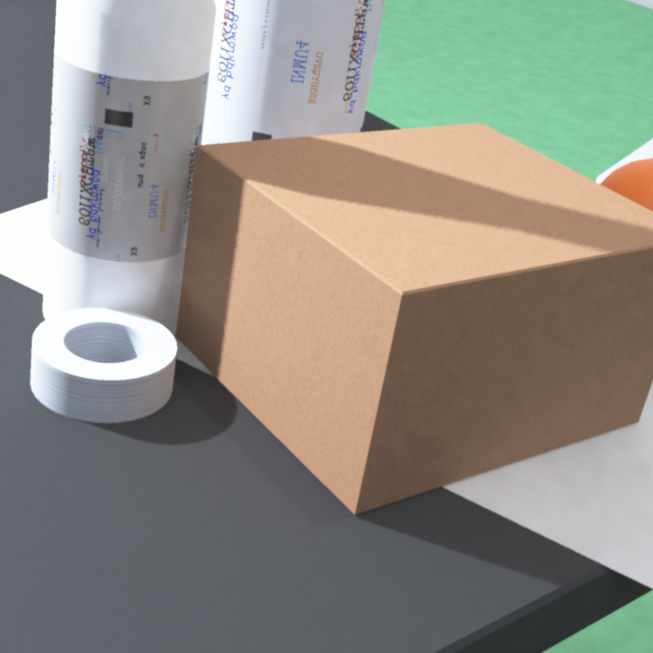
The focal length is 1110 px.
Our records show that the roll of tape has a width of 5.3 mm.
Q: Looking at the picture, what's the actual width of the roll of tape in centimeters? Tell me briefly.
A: About 5.3 centimeters, going by the photo. Is 5.3 mm a typo?
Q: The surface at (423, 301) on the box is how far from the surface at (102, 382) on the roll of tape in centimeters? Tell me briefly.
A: Approximately 12.7 centimeters.
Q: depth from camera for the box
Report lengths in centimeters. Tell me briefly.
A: I'd say 35.6 centimeters.
